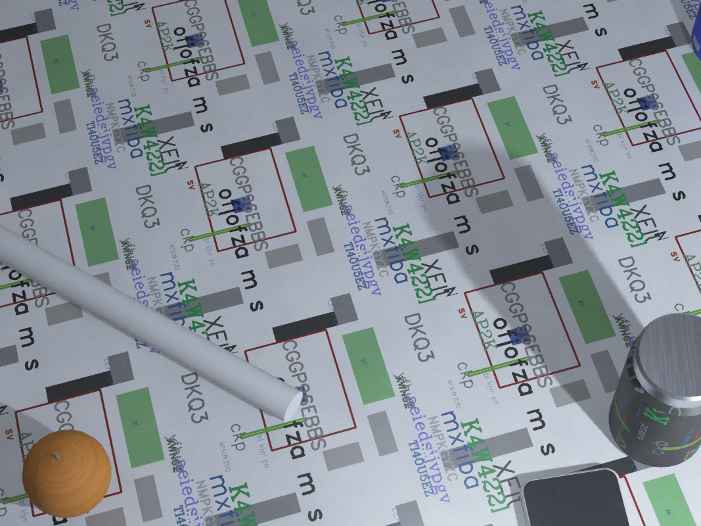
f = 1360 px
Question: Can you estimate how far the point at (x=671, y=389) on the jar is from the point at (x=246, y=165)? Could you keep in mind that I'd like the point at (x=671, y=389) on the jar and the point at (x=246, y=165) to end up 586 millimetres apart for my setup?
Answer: 402 millimetres.

